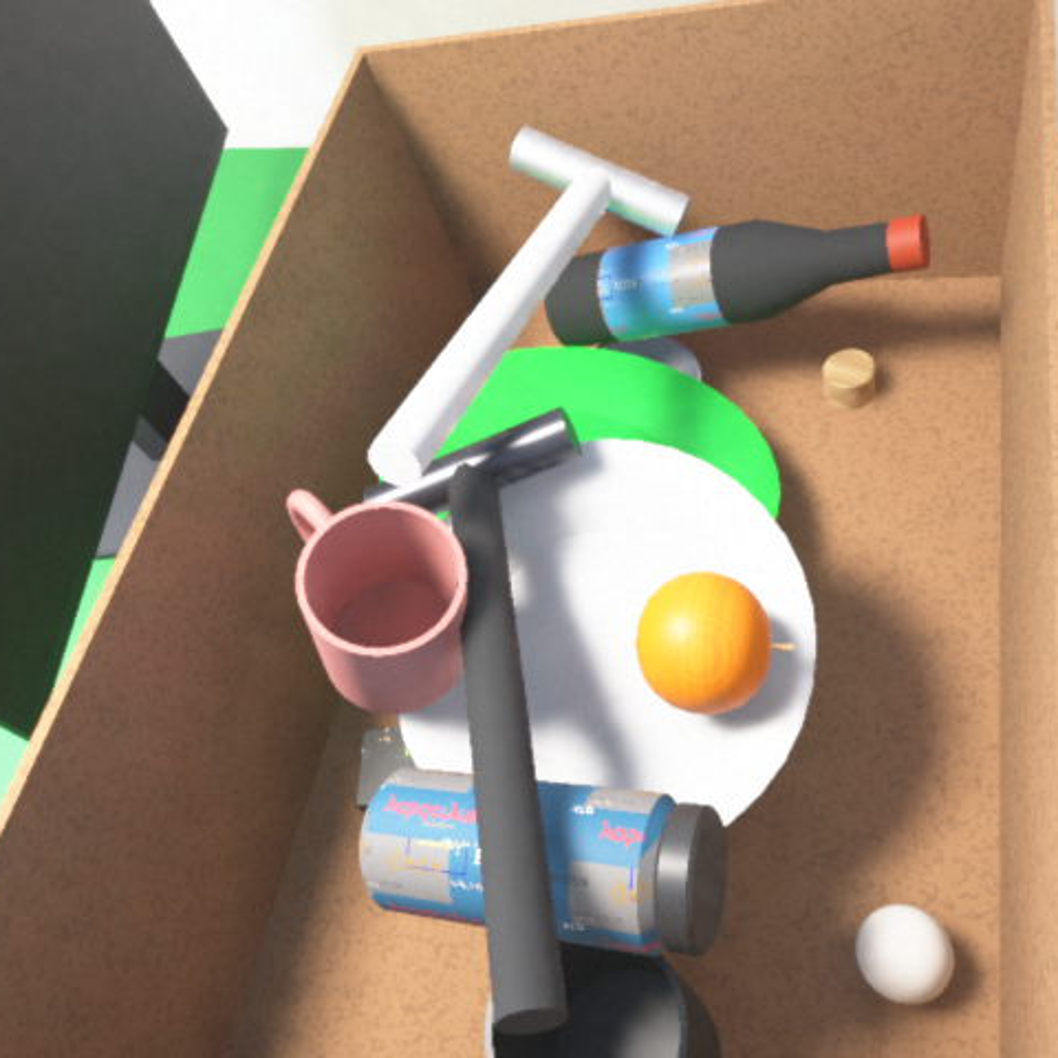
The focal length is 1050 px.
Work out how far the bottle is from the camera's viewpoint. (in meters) 0.617 meters
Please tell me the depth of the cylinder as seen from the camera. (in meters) 0.662 meters
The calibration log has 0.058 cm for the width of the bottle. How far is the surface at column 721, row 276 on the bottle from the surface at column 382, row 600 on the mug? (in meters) 0.278 meters
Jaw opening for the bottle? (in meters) It looks closer to 0.058 meters, so I'd double-check that 0.058 cm.
